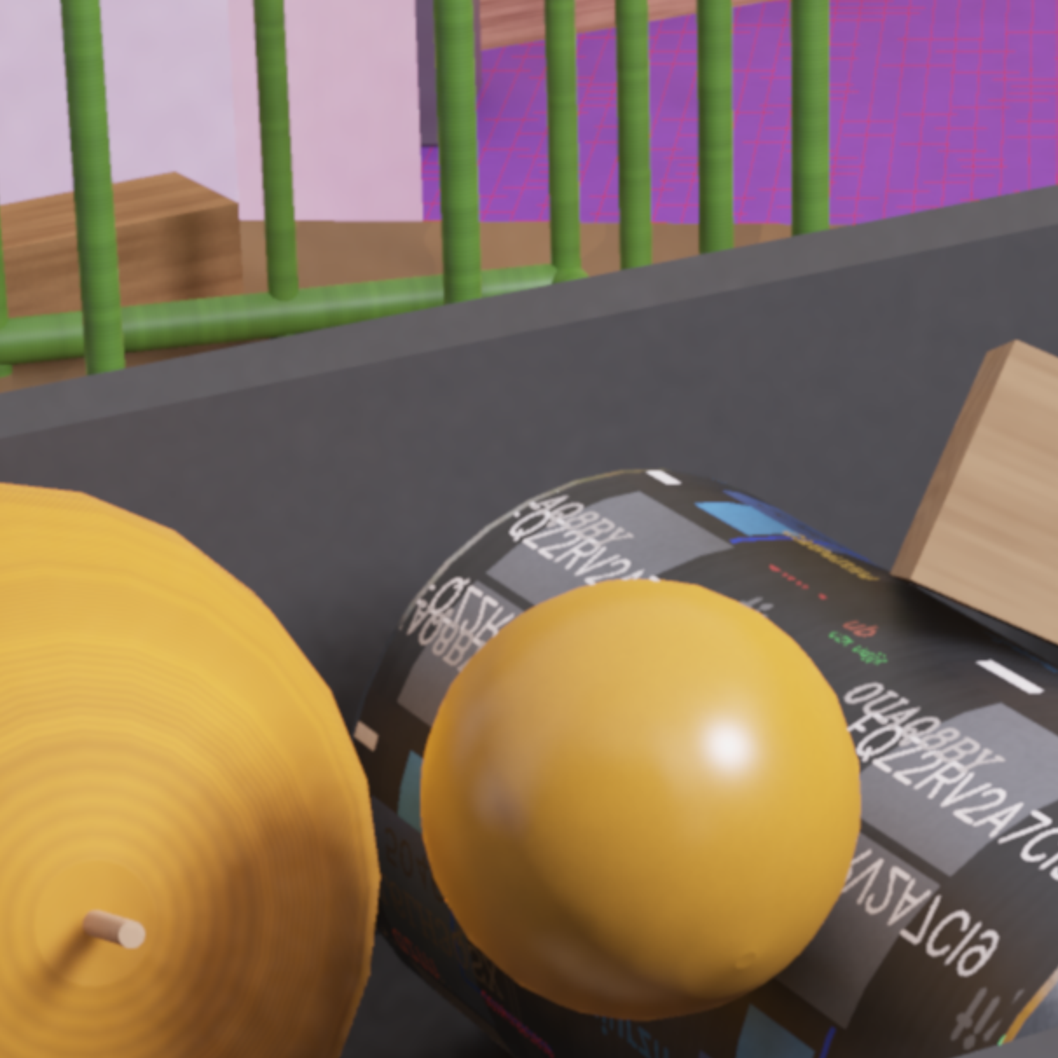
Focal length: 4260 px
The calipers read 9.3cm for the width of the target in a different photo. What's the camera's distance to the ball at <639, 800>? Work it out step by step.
Physical span ≈ 3.9 cm
Opposite edges: (421, 800), (859, 800)
Apparent span = 859 - 421 = 438 px
Depth = focal length · physical span / apparent span = 4260 · 3.9 / 438 = 37.9 cm
